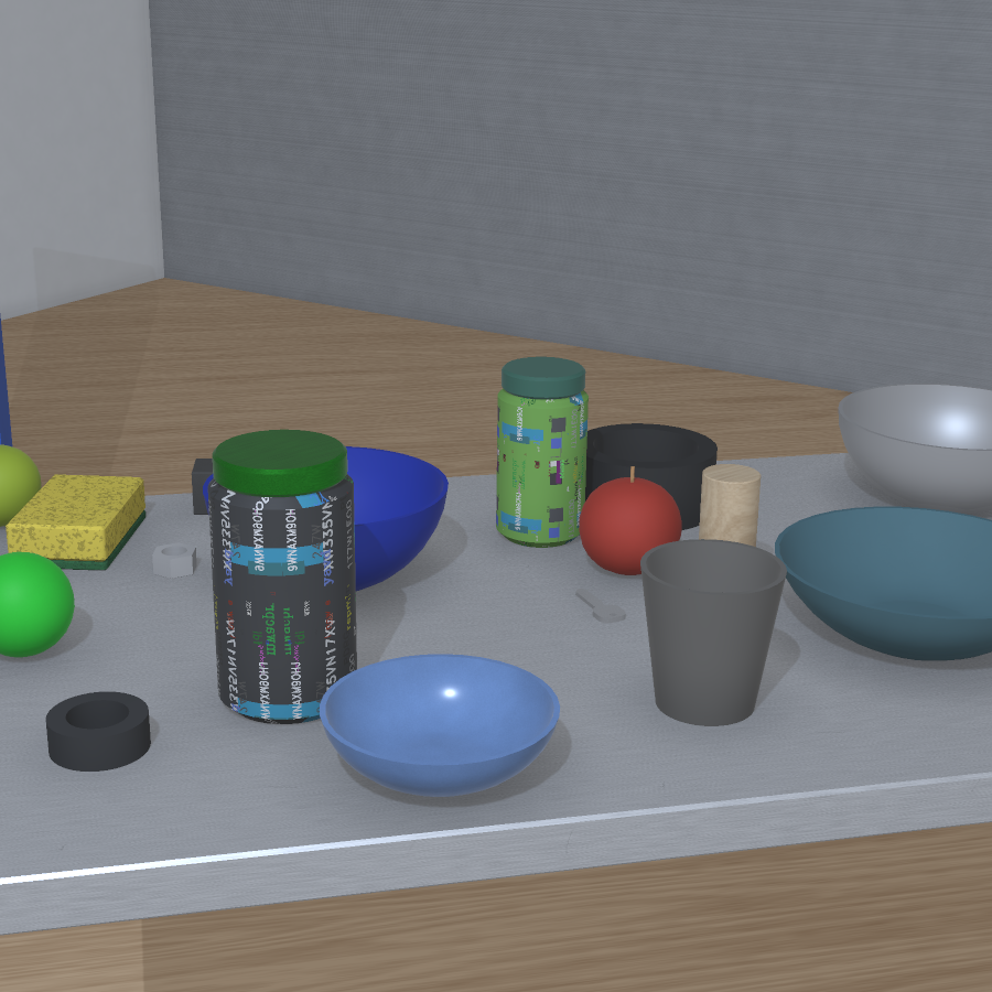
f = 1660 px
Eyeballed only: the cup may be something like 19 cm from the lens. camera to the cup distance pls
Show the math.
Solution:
Actual size ~ 10.5 cm
Opposite edges: (713, 540), (713, 725)
Size in pixels = 725 - 540 = 185 px
Depth = focal length * actual size / size in pixels = 1660 * 10.5 / 185 = 94.2 cm
